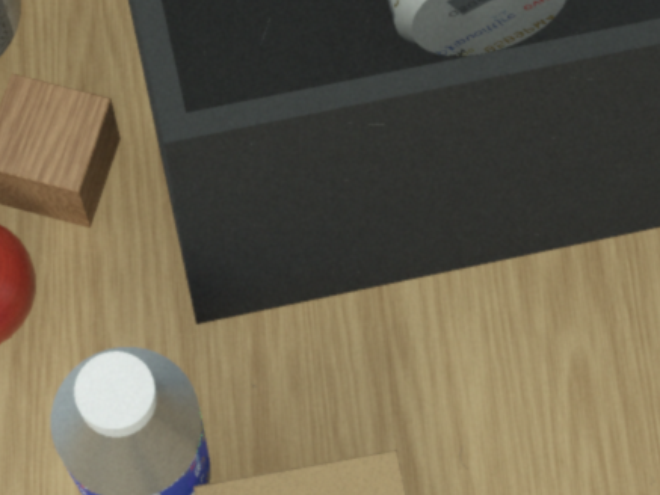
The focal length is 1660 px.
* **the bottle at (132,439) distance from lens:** 639 mm
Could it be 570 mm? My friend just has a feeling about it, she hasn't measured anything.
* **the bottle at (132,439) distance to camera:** 639 mm
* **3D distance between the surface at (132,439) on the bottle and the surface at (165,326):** 154 mm
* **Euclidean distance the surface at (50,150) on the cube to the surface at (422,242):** 177 mm
